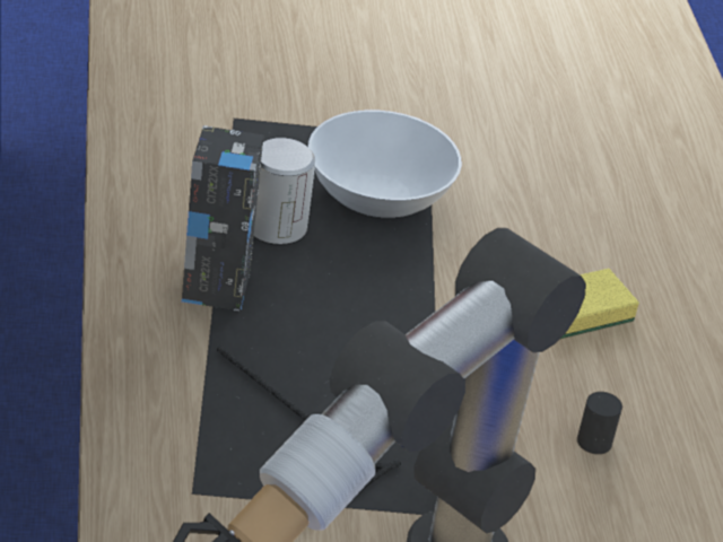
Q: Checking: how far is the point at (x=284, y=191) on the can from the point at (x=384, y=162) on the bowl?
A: About 0.23 meters.
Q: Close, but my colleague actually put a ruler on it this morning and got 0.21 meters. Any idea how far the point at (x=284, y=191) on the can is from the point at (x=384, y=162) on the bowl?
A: 0.21 meters.
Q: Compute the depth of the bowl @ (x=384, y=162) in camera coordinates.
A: About 2.16 meters.
